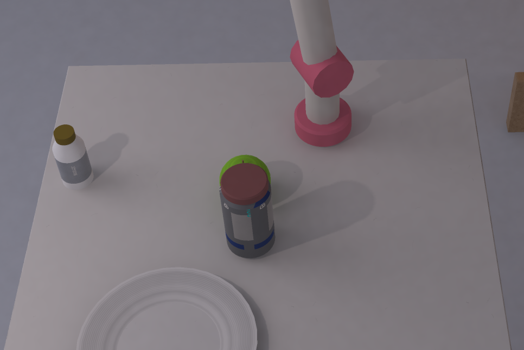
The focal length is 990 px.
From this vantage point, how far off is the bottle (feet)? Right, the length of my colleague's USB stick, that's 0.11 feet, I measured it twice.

4.8

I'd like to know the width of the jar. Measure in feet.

0.2

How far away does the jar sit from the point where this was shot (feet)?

4.4

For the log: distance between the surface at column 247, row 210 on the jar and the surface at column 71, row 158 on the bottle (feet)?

1

